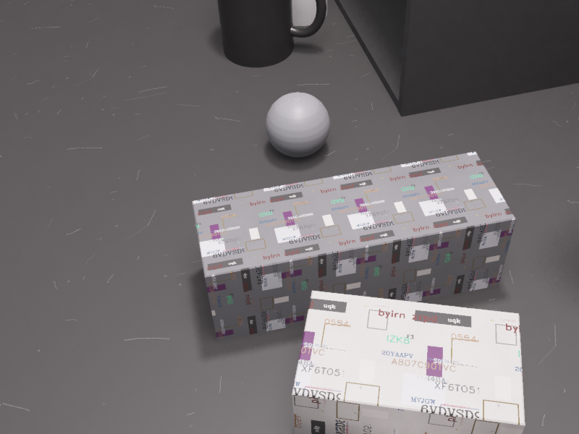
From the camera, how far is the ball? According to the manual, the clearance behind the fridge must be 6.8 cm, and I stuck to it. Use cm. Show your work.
Physical span ≈ 5.5 cm
Opposite edges: (265, 124), (329, 124)
Span in the image = 329 - 265 = 64 px
Focal length ≈ 720 px
Distance = focal length * physical span / span in the image = 720 * 5.5 / 64 = 61.9 cm
